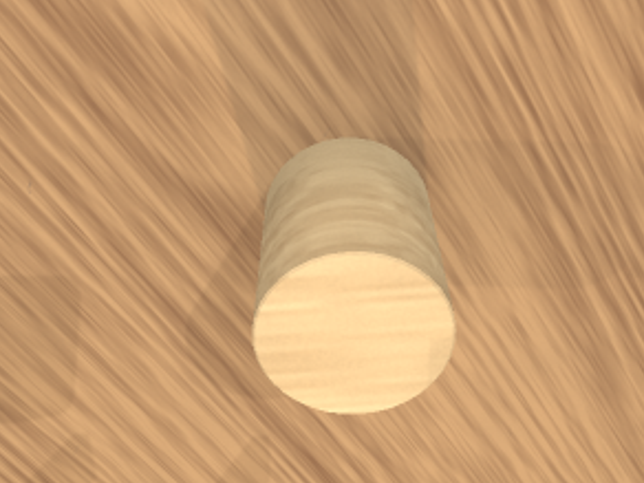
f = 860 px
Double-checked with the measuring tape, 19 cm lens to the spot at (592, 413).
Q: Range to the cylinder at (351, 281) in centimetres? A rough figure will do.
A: about 12 cm
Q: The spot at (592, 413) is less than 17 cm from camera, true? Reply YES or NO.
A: NO
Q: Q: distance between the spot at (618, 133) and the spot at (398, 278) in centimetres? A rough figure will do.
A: about 6 cm
